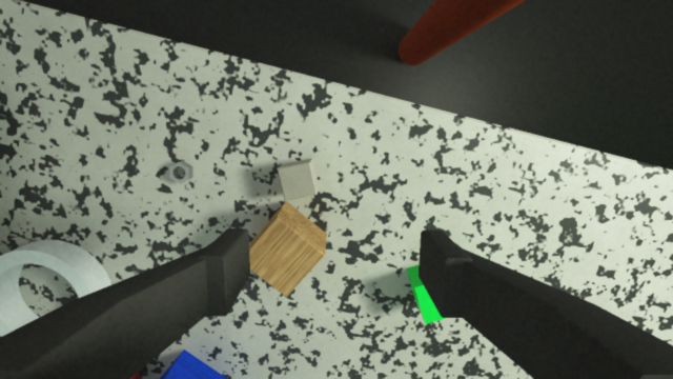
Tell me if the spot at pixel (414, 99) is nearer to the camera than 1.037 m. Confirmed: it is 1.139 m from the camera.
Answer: no
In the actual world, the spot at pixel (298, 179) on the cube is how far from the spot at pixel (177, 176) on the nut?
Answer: 0.123 m
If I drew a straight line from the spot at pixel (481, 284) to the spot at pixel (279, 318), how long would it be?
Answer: 0.288 m
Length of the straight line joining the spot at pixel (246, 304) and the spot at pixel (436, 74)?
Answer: 1.015 m
